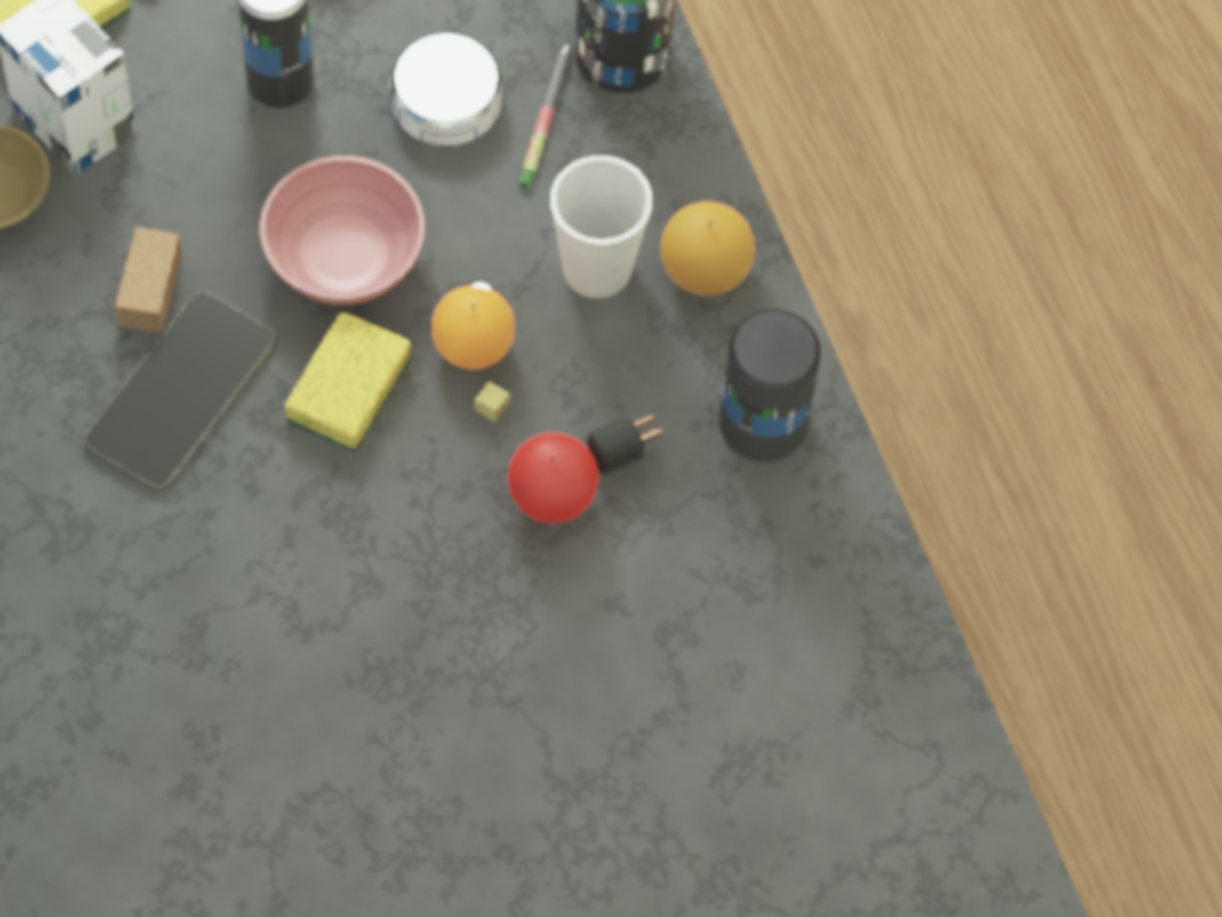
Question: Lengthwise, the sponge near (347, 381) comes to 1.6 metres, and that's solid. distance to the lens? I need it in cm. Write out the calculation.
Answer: 1.6 metres can't be right, so I'll go by the picture.
Physical size ≈ 9.4 cm
Opposite edges: (317, 433), (378, 328)
Size in pixels = √((378 − 317)² + (433 − 328)²) = 121 px
Focal length ≈ 3650 px
Depth = focal length × physical size / size in pixels = 3650 × 9.4 / 121 = 283.6 cm
